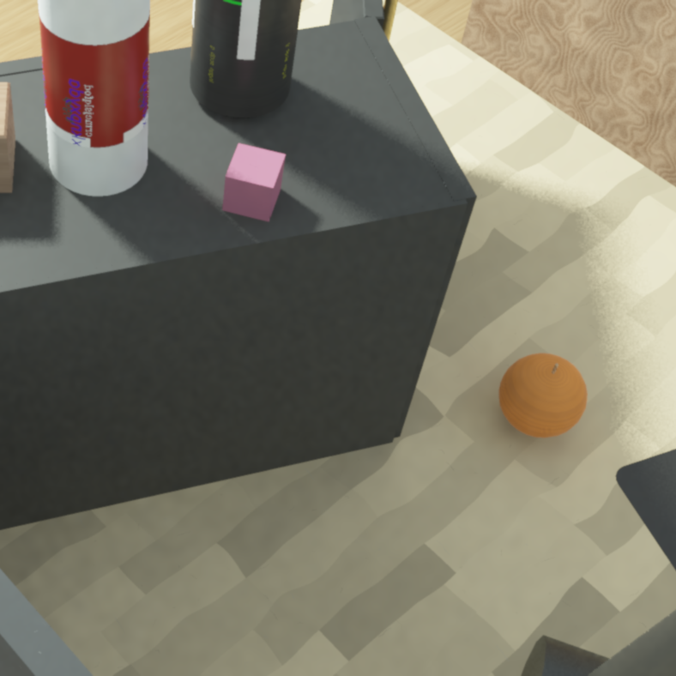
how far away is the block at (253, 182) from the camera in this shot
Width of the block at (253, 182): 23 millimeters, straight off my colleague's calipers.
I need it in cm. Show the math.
Physical size = 2.3 cm (as stated)
Edges: (225, 175), (279, 188)
Apparent size = √((279 − 225)² + (188 − 175)²) = 56 px
Focal length ≈ 1260 px
Distance = focal length × physical size / apparent size = 1260 × 2.3 / 56 = 51.8 cm
